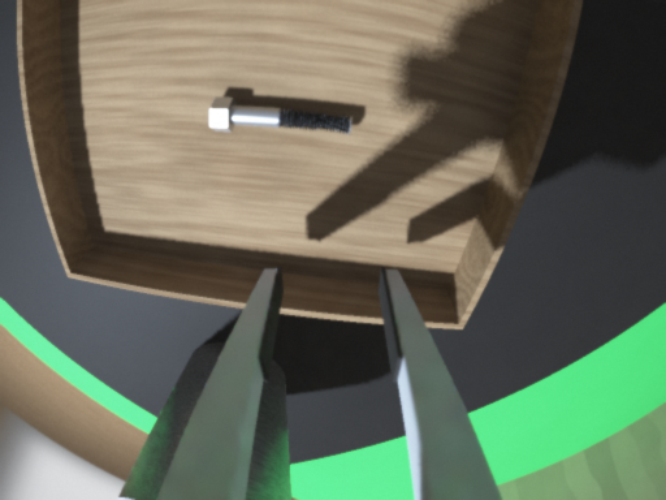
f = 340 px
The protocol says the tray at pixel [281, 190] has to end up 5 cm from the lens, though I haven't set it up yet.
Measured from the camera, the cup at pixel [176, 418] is 12 cm away.
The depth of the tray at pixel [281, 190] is 11 cm.
